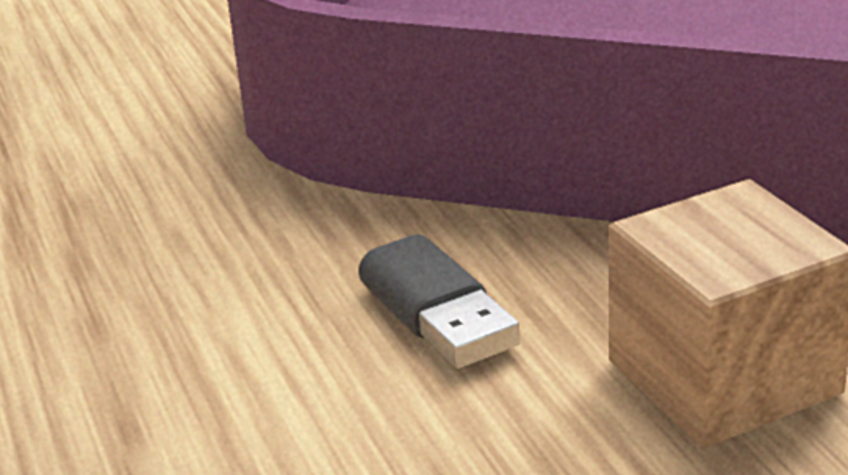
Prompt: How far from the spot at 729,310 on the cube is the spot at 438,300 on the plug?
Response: Around 55 millimeters.

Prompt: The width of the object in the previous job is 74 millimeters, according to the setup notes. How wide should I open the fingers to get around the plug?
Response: Around 13 millimeters.

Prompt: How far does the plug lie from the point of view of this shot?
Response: Around 247 millimeters.

